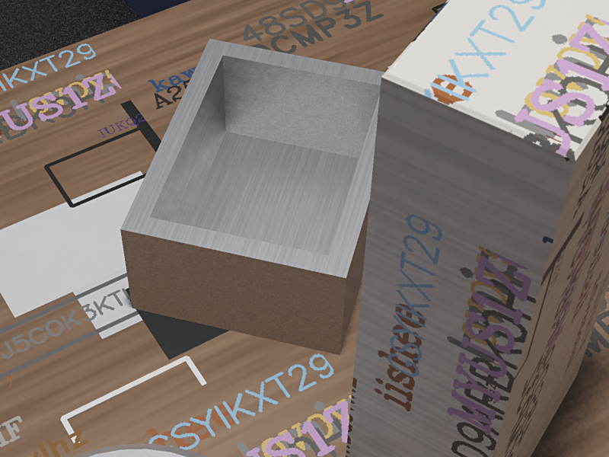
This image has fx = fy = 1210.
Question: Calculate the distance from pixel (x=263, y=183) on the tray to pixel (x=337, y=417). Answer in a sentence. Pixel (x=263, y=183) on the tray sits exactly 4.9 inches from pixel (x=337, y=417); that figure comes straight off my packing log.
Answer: The direct distance between pixel (x=263, y=183) on the tray and pixel (x=337, y=417) works out to 4.9 inches.

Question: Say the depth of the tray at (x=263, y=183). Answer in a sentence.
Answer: Measured from the camera, the tray at (x=263, y=183) is 21.7 inches away.

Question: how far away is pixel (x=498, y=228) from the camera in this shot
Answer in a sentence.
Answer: The depth of pixel (x=498, y=228) is 11.4 inches.

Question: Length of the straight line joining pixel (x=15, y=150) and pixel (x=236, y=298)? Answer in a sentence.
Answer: Pixel (x=15, y=150) and pixel (x=236, y=298) are 5.9 inches apart.

